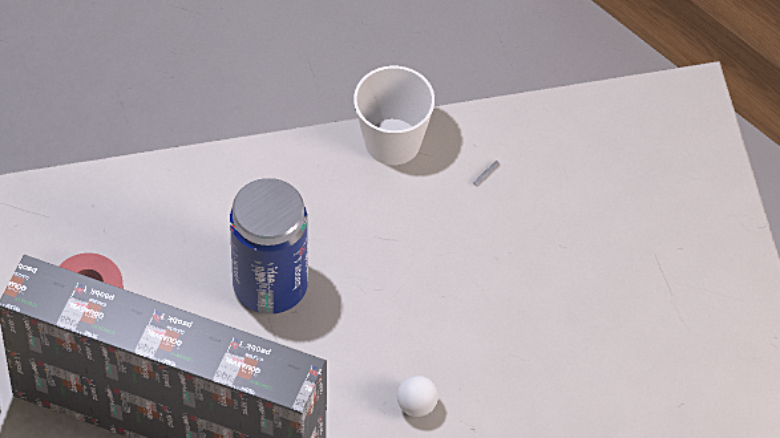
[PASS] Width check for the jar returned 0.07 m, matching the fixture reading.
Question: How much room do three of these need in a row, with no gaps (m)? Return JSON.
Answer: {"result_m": 0.21}

